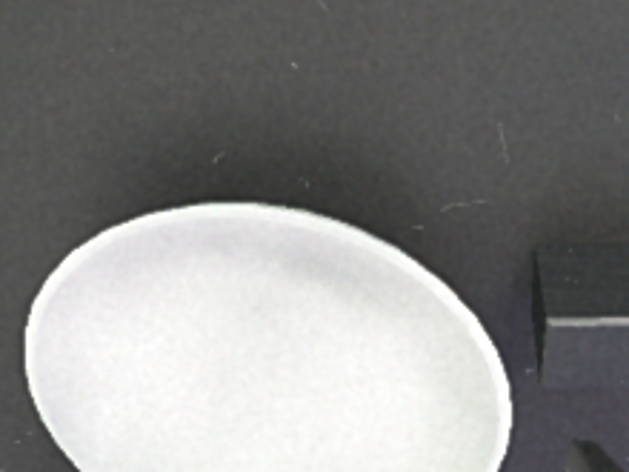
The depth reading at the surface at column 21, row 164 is 8.4 inches.
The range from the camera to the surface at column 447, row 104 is 7.4 inches.
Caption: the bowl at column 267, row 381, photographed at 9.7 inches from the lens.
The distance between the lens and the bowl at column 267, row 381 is 9.7 inches.
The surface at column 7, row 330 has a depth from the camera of 10.1 inches.
